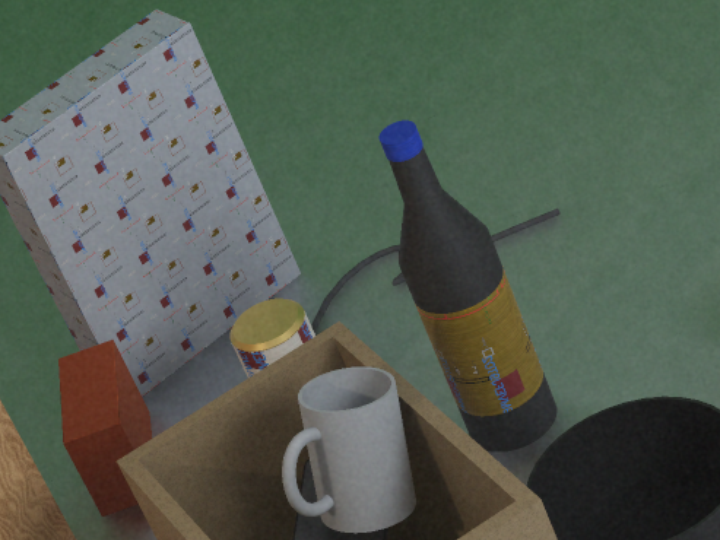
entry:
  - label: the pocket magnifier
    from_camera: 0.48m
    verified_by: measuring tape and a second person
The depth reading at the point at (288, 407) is 2.14m.
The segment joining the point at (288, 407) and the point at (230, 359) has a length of 0.41m.
